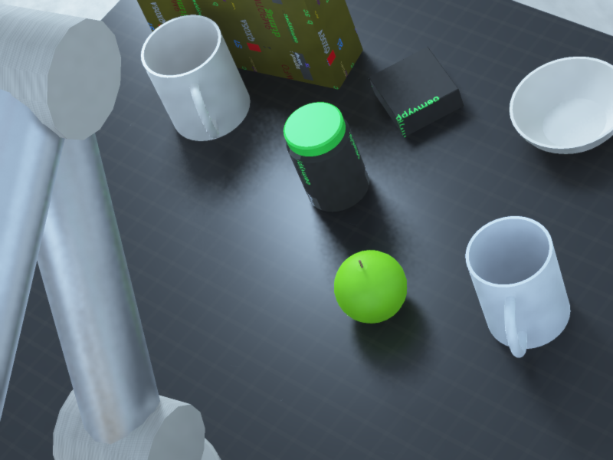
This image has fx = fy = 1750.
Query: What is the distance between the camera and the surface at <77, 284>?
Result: That's 1.43 m.
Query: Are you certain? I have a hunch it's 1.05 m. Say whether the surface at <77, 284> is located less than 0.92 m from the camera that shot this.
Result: No.
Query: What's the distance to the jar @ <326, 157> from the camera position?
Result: 1.76 m or so.
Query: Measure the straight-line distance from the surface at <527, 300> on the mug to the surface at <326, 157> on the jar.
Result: It comes to 0.28 m.
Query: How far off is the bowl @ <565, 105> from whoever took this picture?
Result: That's 1.82 m.
